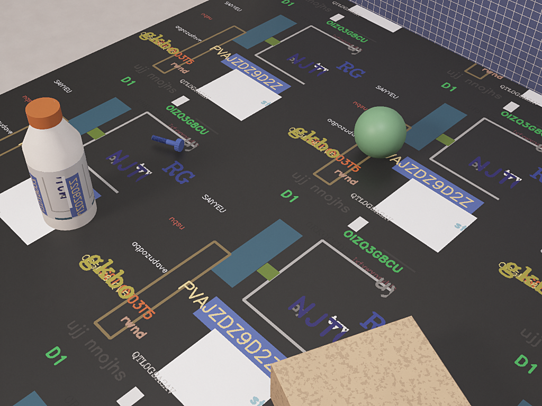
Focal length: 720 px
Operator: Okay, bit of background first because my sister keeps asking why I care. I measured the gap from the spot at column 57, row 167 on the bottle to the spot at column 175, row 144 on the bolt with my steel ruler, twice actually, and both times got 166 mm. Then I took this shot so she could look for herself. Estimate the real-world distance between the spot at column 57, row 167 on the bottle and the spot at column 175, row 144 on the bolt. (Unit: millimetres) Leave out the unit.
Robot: 166
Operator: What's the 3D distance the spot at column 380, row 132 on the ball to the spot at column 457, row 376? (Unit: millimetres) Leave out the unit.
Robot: 273
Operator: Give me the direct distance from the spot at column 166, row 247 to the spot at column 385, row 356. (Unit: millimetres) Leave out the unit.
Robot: 251
